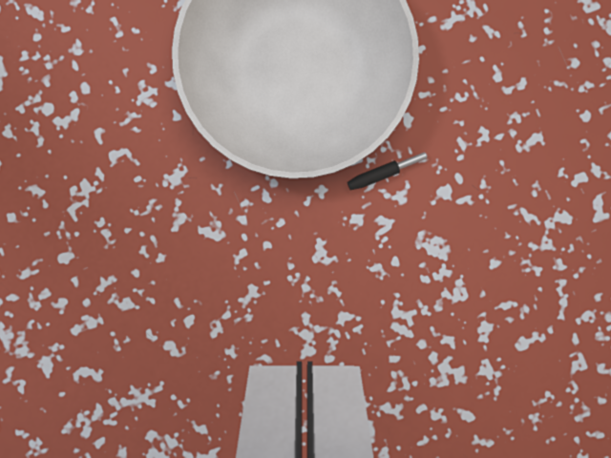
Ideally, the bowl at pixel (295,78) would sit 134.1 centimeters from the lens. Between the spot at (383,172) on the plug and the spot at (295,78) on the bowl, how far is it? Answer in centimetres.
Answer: 7.4 cm
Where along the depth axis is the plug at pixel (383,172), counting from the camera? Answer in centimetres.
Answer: 33.3 cm
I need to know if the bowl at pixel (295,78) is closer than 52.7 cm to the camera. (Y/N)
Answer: Y
